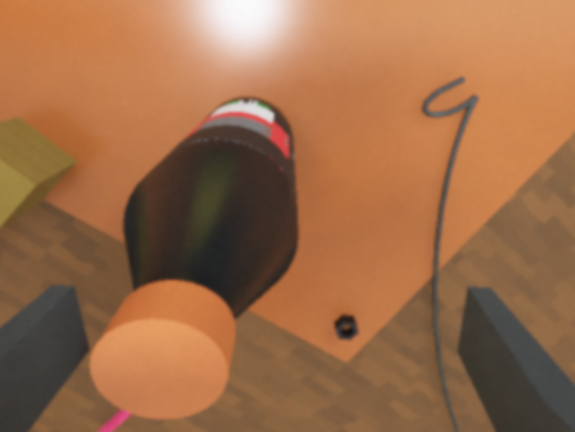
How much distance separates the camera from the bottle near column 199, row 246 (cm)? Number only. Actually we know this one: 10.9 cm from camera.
10.9
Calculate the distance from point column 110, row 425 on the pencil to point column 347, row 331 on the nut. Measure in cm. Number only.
25.8
